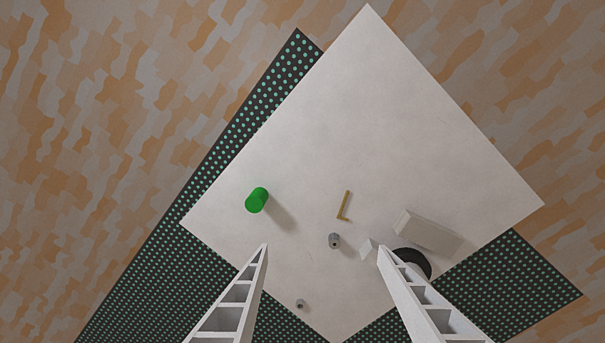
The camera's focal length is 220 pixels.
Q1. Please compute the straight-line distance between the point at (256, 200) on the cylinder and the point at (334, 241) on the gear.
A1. Approx. 161 millimeters.

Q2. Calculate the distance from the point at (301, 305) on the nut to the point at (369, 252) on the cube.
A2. Approx. 208 millimeters.

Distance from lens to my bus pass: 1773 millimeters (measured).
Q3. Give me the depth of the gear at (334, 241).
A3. Approx. 406 millimeters.

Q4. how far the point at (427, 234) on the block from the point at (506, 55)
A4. Approx. 1029 millimeters.

